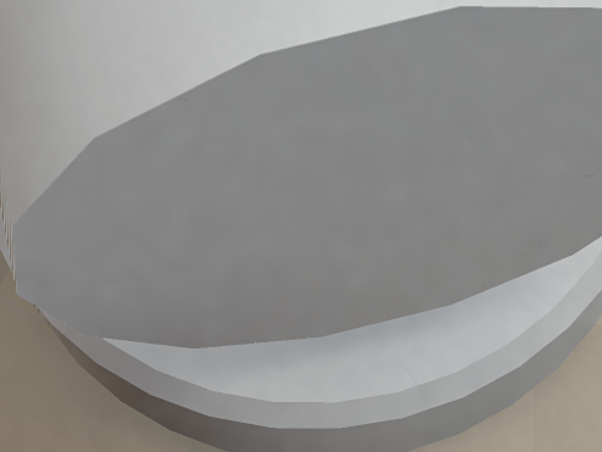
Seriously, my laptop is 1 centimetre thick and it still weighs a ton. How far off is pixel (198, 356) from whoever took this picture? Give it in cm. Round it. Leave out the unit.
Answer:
30
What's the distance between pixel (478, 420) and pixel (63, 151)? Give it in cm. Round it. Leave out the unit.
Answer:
15
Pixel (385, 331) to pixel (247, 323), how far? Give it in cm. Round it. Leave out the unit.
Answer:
4
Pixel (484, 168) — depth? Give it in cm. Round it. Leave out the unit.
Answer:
23
